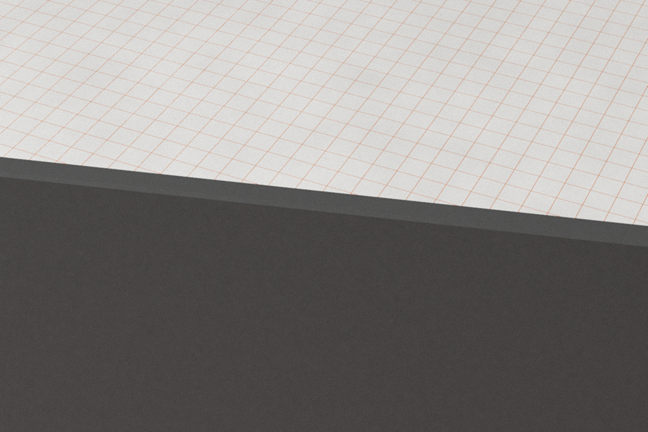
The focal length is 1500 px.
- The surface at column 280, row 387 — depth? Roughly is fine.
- The depth is 0.47 m.
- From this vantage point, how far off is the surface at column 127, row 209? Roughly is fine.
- Around 0.42 m.
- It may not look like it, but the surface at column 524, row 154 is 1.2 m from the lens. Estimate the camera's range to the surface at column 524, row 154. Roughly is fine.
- Depth: 1.2 m.
